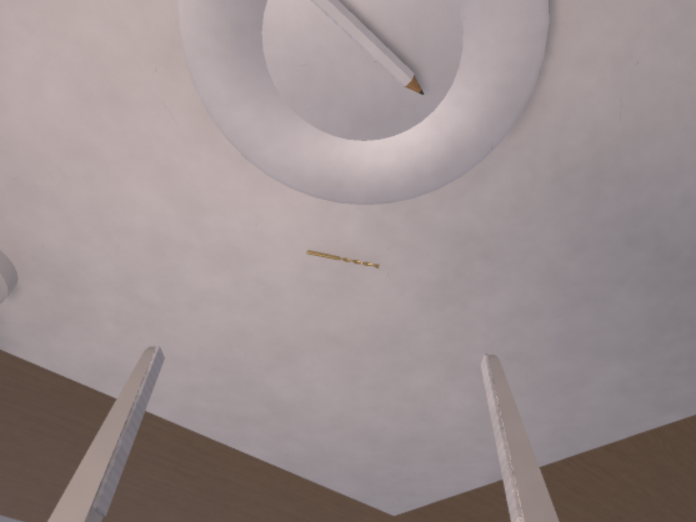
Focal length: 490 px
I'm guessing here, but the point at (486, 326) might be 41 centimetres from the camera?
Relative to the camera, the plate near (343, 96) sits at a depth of 32.8 centimetres.
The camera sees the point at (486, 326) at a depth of 48 centimetres.
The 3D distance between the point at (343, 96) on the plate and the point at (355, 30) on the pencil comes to 4.8 centimetres.
